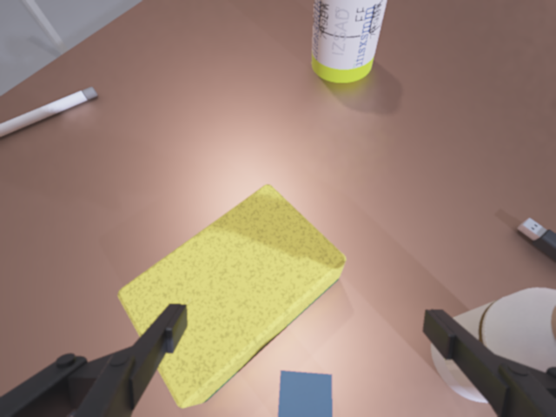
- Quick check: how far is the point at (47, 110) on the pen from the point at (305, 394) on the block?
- 33.7 cm.
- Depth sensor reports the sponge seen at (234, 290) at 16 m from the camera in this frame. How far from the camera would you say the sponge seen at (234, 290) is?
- I think there's been a mix-up: it looks like 16.1 cm, not 16 m.
